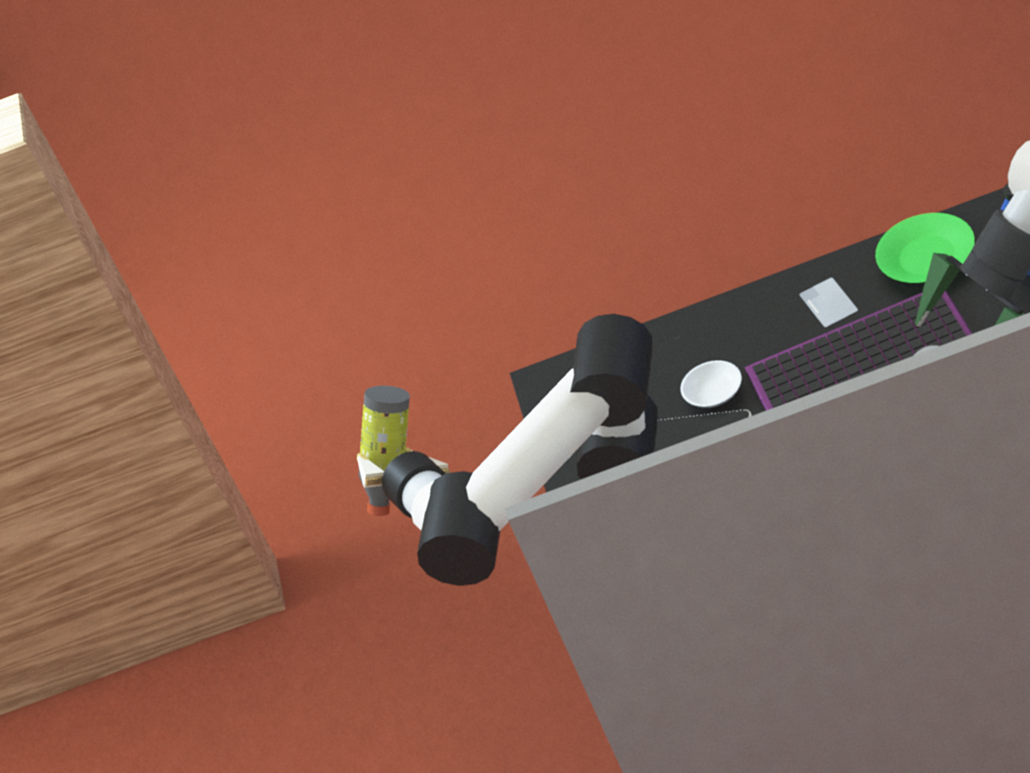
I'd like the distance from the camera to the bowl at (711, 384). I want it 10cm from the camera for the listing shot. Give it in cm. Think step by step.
True span ≈ 8.7 cm
Edge pixels: (681, 394), (740, 374)
Apparent span = √((740 - 681)² + (394 - 374)²) = 62 px
Focal length ≈ 2740 px
Depth = focal length · true span / apparent span = 2740 · 8.7 / 62 = 384.5 cm
